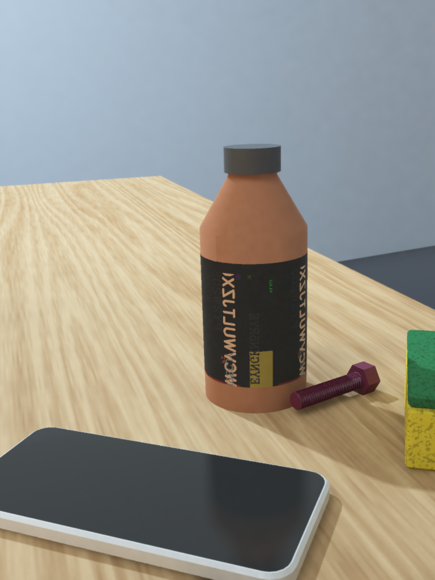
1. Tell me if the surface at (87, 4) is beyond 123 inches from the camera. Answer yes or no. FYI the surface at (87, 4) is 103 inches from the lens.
no
